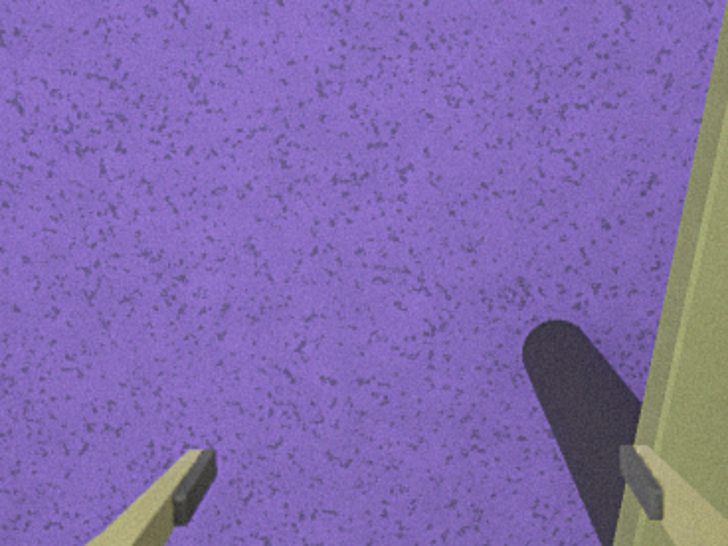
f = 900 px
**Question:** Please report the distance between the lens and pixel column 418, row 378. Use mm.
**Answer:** about 1164mm

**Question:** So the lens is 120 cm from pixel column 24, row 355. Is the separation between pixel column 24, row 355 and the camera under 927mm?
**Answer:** nope

